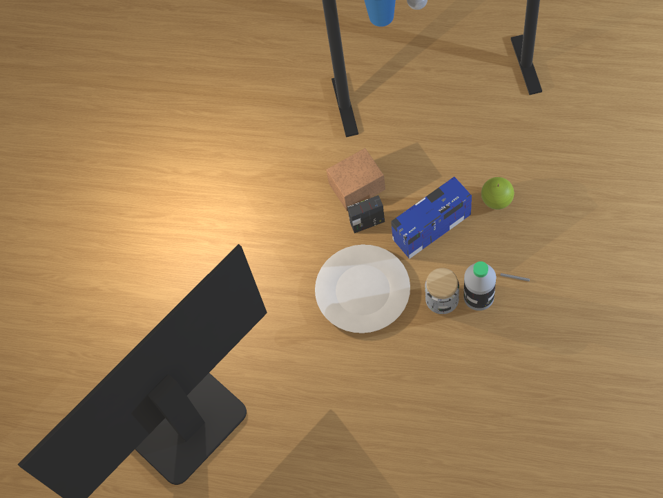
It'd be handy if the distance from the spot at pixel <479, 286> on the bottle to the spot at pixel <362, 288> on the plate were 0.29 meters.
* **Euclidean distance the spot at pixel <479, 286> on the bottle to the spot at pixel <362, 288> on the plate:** 0.28 meters
